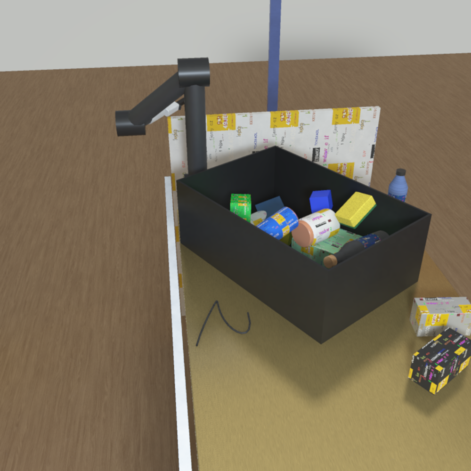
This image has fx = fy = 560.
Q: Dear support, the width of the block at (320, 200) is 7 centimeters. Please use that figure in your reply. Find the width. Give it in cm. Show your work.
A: Actual size ≈ 7.0 cm (from the question)
There's nothing to calculate: the width is 7.0 cm.
